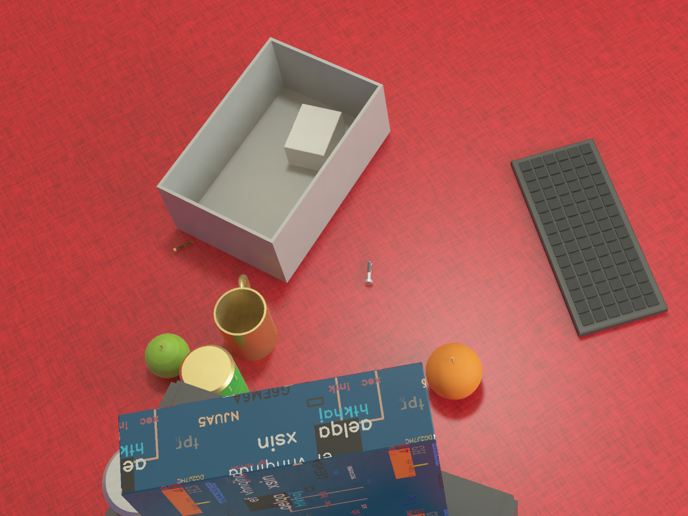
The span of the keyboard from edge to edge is 0.13 m.
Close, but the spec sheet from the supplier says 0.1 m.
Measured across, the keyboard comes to 0.1 m.
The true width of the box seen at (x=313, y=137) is 0.06 m.
